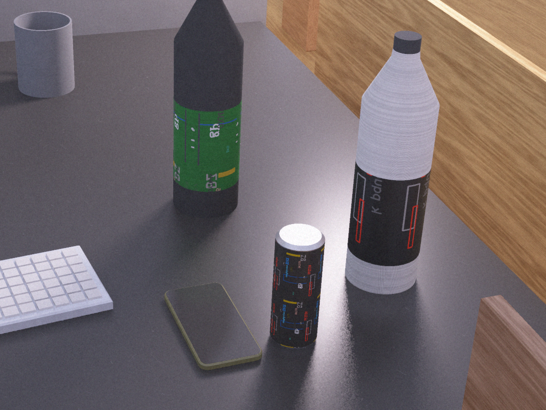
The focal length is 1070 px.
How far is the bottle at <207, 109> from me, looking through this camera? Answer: 133.8 cm
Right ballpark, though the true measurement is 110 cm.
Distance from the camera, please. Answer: 110 cm
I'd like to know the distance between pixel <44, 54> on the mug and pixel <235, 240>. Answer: 43.7 cm
